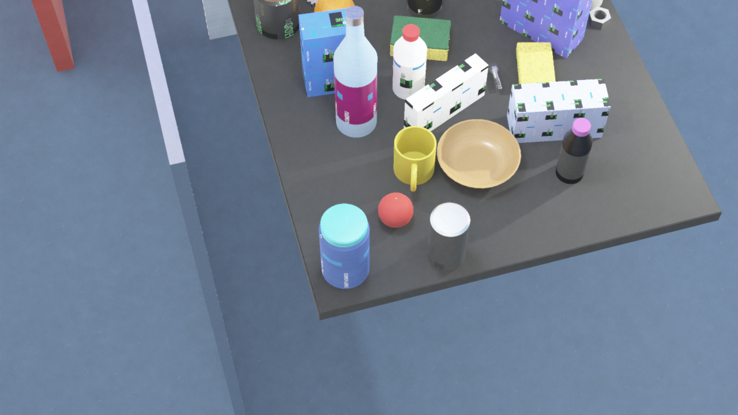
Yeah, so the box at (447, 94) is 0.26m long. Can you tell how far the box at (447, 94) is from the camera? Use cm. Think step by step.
True size = 26.0 cm (your figure)
Opposite edges: (404, 124), (487, 69)
Apparent size = sqrt((487 - 404)**2 + (124 - 69)**2) = 100 px
Focal length ~ 1150 px
Distance from the camera = focal length * true size / apparent size = 1150 * 26.0 / 100 = 299.0 cm
